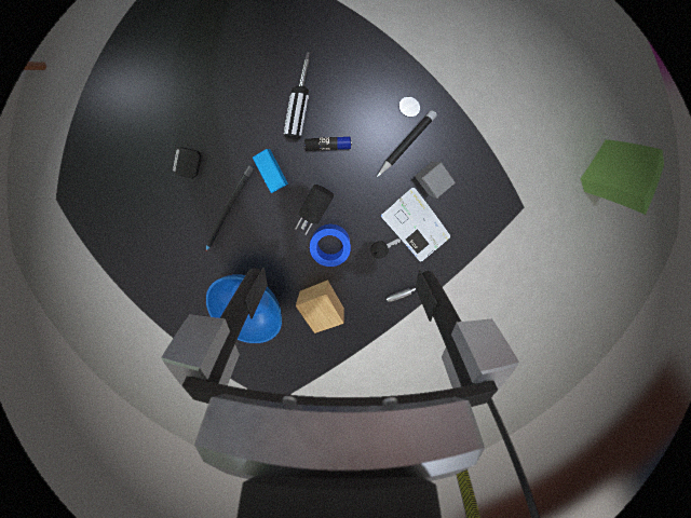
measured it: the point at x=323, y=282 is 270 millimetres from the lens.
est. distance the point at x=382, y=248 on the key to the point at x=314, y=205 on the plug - 91 millimetres.
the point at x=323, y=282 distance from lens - 270 millimetres.
